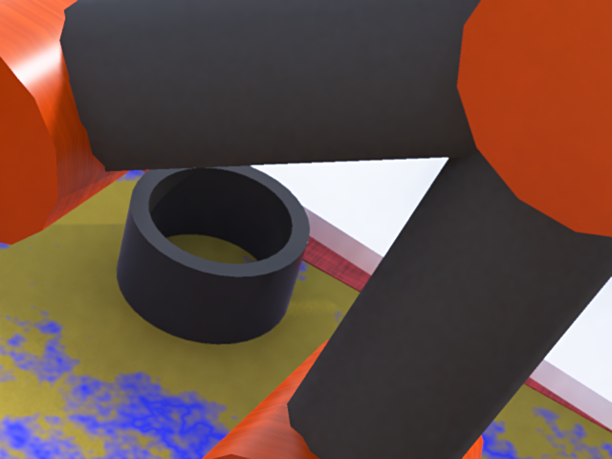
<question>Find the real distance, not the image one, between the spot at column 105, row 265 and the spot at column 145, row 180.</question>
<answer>53 millimeters</answer>
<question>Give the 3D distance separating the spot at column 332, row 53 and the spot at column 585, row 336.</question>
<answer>422 millimeters</answer>
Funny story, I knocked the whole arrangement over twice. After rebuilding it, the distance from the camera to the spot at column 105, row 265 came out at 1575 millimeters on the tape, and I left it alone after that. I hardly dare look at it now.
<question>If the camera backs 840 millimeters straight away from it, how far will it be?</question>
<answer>2415 millimeters</answer>
